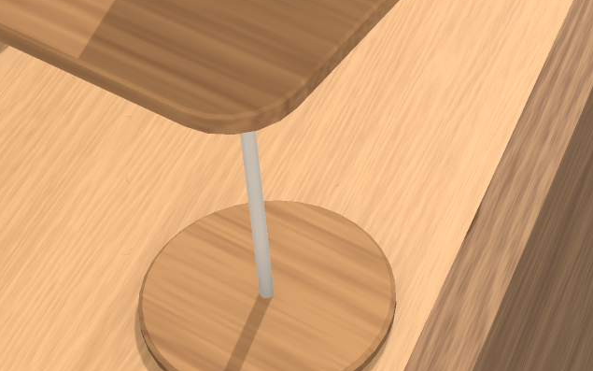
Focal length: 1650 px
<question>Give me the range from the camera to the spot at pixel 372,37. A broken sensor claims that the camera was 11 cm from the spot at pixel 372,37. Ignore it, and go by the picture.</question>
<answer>~80.6 cm</answer>
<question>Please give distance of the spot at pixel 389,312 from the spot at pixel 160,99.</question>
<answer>~23.6 cm</answer>
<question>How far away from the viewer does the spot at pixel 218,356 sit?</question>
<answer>~66.9 cm</answer>
